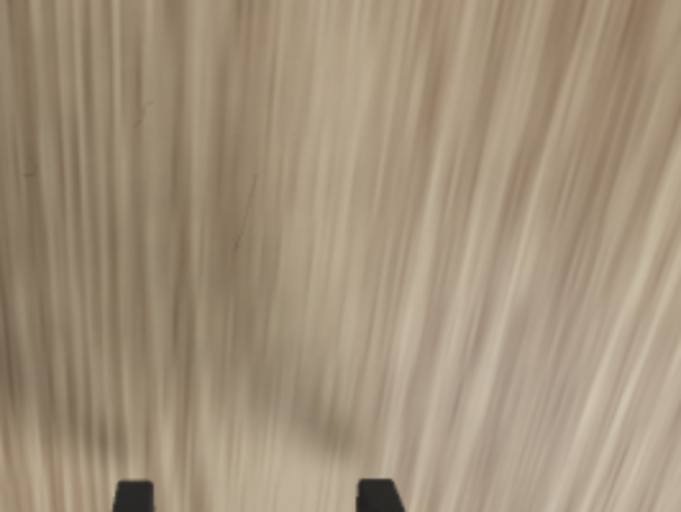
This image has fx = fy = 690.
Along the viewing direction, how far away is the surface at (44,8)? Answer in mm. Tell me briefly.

I'd say 116 millimetres.

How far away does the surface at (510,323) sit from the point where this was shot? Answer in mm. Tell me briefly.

154 millimetres.

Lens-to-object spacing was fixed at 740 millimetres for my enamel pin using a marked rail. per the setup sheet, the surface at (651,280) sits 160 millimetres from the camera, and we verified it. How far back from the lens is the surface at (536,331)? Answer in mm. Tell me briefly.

160 millimetres.

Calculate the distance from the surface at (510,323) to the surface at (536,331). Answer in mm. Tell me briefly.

6 millimetres

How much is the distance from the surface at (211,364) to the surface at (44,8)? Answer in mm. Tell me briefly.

I get 78 millimetres.

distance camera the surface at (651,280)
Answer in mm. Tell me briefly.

From what you told me, 160 millimetres.

